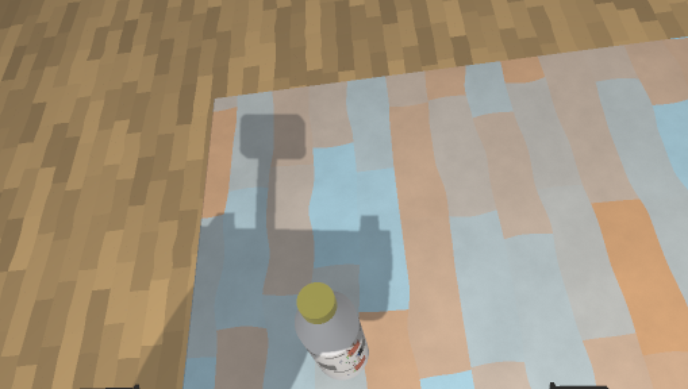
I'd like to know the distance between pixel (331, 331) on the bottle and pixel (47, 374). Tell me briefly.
About 1084 mm apart.
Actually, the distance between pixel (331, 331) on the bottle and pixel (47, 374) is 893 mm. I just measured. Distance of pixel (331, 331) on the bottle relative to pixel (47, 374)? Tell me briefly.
No need to estimate: it's 893 mm.
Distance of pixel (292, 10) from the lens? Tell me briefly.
That's 1467 mm.
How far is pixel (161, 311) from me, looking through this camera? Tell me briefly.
It's 1024 mm away.
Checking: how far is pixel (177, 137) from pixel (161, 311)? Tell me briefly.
447 mm
